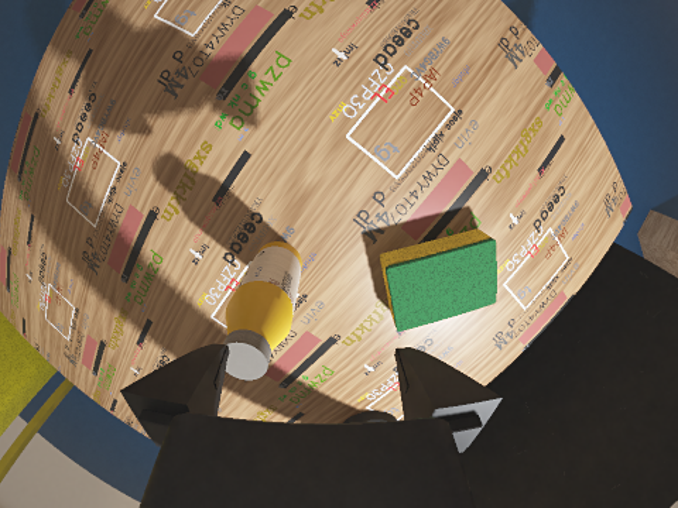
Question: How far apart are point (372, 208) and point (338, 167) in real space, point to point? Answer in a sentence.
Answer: Point (372, 208) and point (338, 167) are 51 mm apart.

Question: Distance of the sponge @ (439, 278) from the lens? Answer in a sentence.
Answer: Seen from the camera, the sponge @ (439, 278) lies at a depth of 270 mm.

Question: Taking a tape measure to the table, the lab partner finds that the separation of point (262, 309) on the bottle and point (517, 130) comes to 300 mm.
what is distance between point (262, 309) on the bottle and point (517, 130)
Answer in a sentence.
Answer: Taking depth into account, point (262, 309) on the bottle and point (517, 130) are 300 mm apart.

